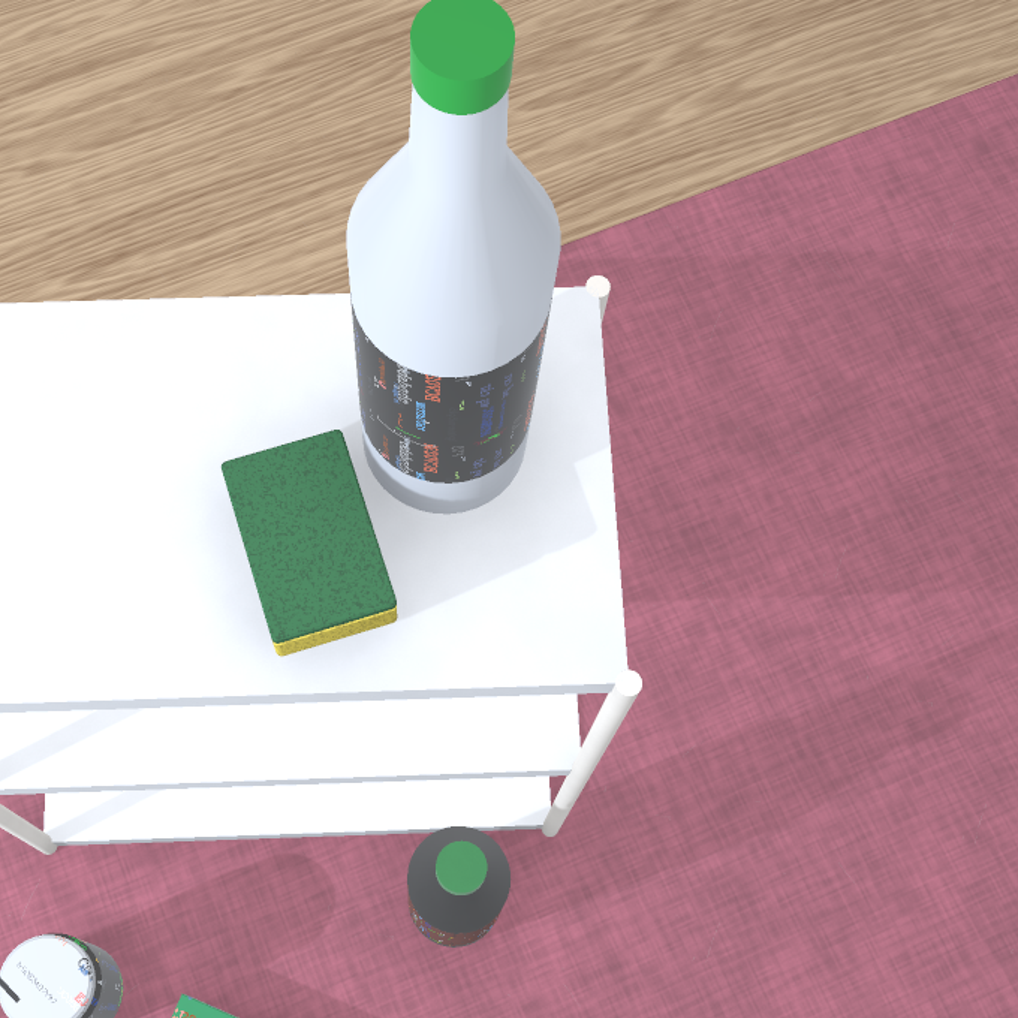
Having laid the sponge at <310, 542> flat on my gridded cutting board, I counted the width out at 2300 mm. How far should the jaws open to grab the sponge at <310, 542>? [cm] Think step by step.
2300 mm can't be right, so I'll go by the picture.
Depth ~ 69.1 cm
Edge pixels: (249, 560), (370, 524)
Span in pixels = sqrt((370 - 249)**2 + (560 - 524)**2) = 126 px
Focal length ~ 1590 px
Real span = depth * span in pixels / focal length = 69.1 * 126 / 1590 = 5.5 cm
